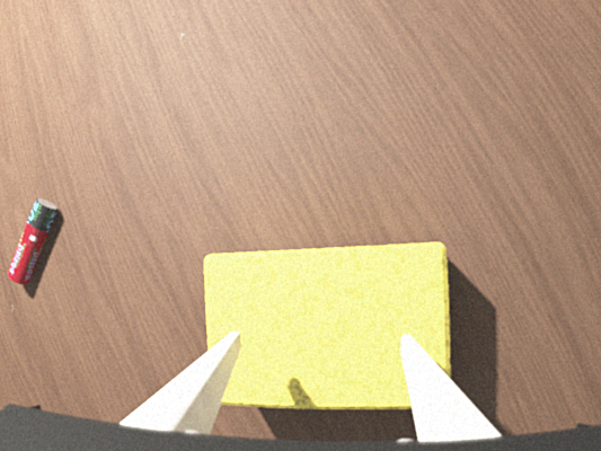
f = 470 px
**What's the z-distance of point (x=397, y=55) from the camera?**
20.5cm

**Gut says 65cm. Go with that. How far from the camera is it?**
20.5cm

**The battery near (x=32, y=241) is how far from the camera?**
23.6cm

